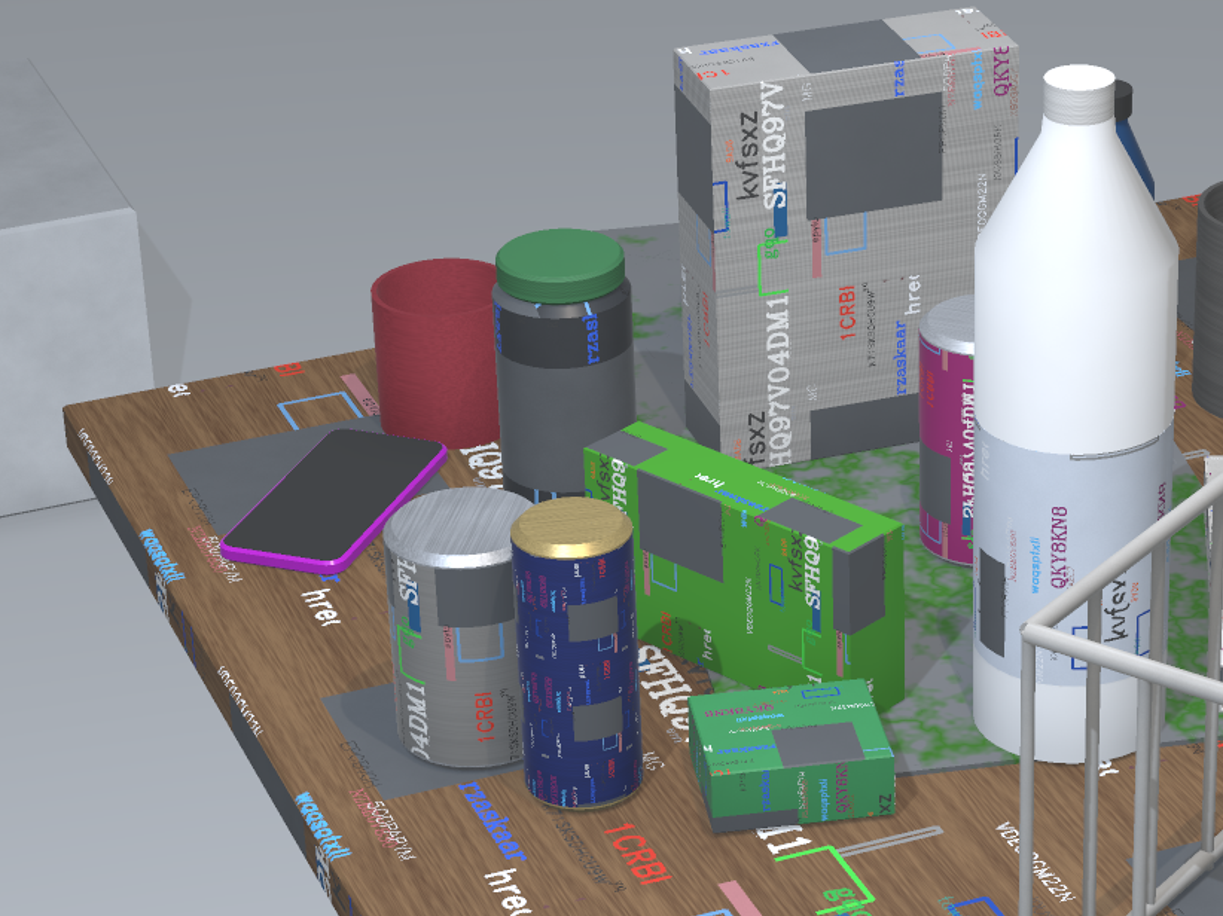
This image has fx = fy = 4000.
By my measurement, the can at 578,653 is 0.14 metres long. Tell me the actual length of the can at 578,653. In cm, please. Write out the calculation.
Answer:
Real size ≈ 14.0 cm (as stated)
Answer: 14.0 cm
